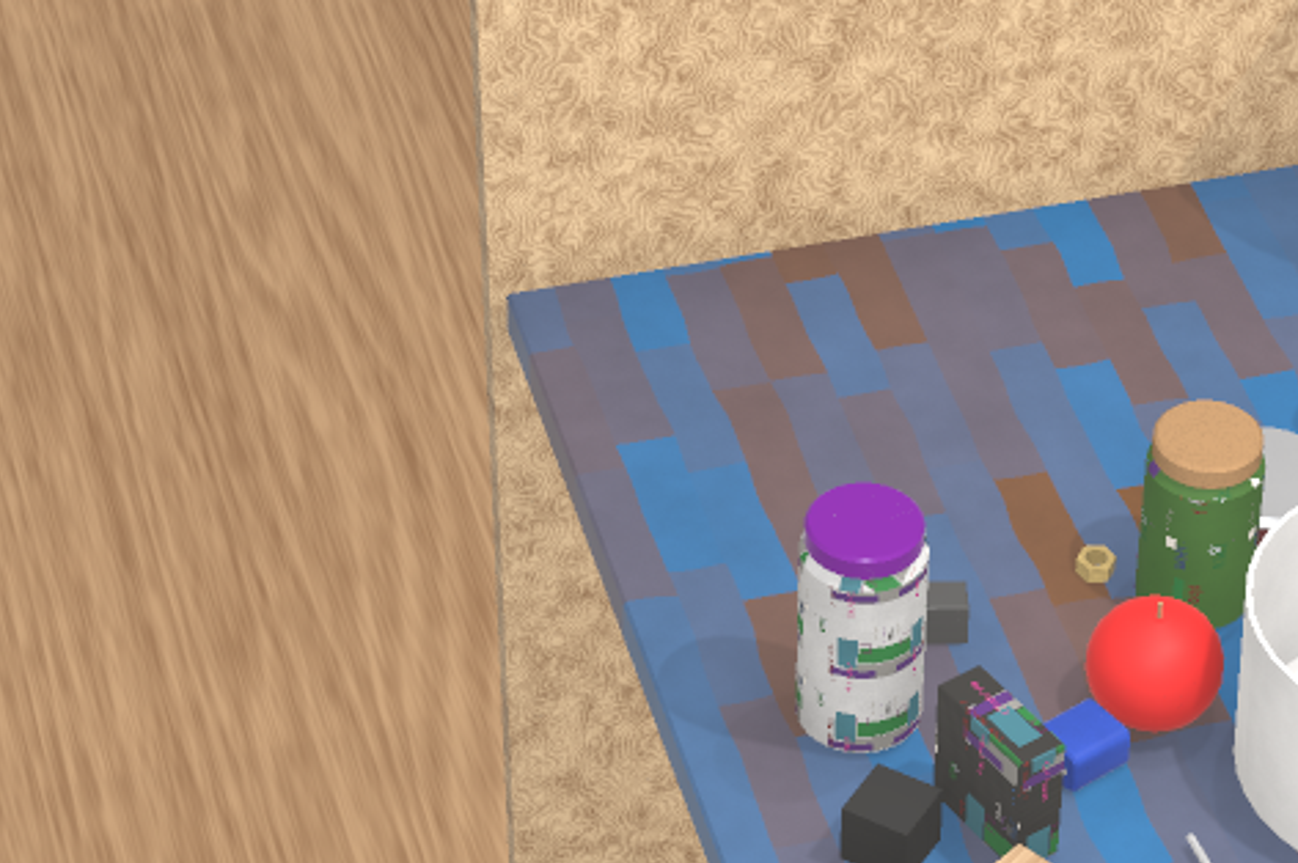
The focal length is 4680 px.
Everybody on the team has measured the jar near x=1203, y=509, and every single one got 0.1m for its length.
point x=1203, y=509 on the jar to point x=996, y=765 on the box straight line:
0.2m.
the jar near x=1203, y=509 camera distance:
2.3m.
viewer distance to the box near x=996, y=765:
2.2m.
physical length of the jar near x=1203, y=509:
0.1m.
